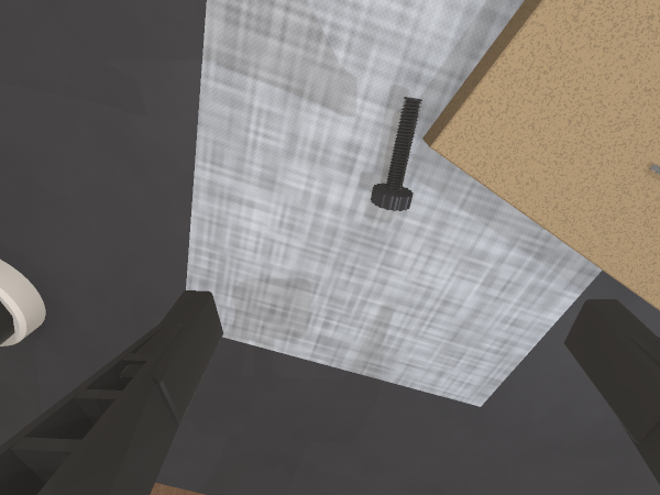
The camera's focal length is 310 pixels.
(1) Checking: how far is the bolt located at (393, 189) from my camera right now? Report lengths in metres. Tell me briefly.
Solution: Looks like 0.18 m.
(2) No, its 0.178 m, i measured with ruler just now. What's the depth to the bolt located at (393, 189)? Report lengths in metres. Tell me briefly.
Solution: Depth: 0.178 m.
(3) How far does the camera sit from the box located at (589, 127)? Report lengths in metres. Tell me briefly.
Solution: The camera is 0.144 m from the box located at (589, 127).
